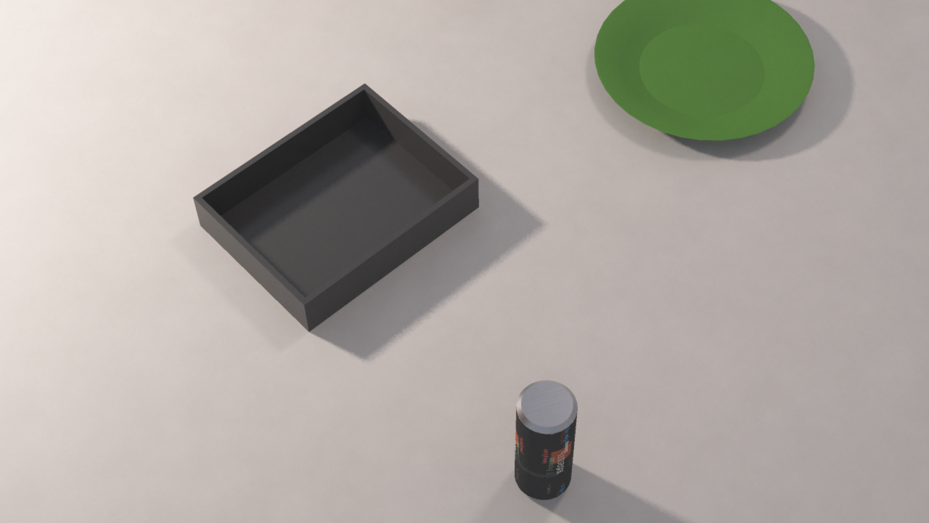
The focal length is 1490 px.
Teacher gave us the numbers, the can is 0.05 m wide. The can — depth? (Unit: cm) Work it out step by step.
Physical size = 5.0 cm (your figure)
Edges: (515, 439), (574, 441)
Size in the image = √((574 − 515)² + (441 − 439)²) = 59 px
Depth = focal length × physical size ÷ size in the image = 1490 × 5.0 ÷ 59 = 126.3 cm
